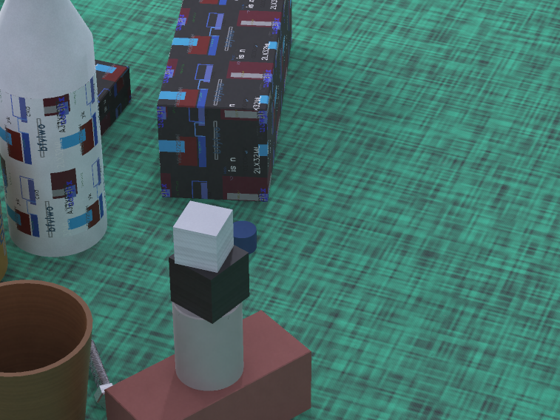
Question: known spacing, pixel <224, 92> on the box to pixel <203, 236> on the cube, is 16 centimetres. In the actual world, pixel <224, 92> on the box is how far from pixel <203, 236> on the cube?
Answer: Straight line: 16 centimetres.

